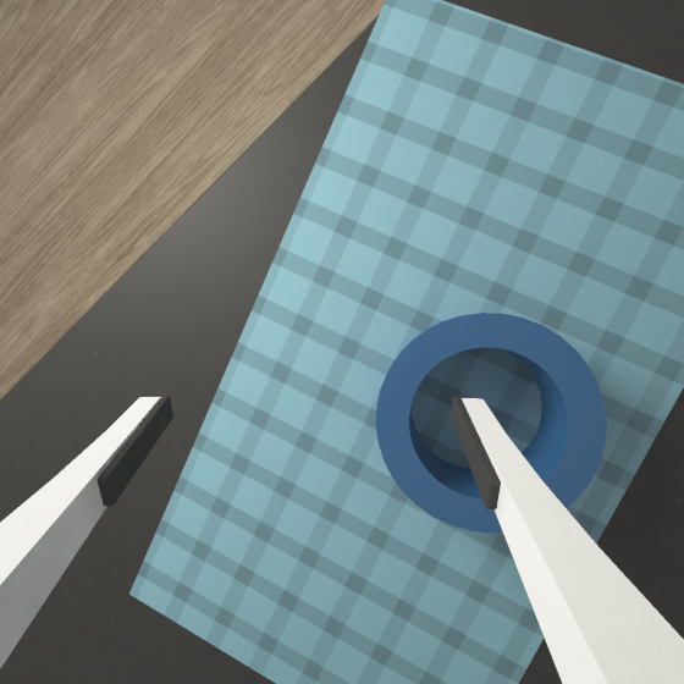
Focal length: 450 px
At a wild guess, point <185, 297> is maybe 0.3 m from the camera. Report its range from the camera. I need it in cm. 29.9
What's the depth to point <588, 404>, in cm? 21.4
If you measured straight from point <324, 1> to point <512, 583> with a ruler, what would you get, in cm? 124.3
